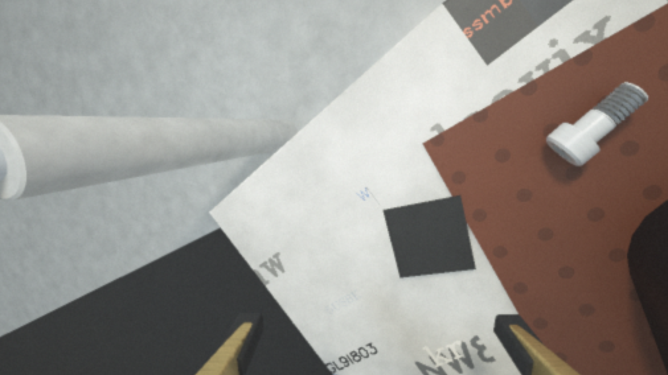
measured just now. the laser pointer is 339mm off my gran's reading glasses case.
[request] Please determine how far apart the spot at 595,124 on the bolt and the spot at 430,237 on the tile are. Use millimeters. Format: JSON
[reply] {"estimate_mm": 117}
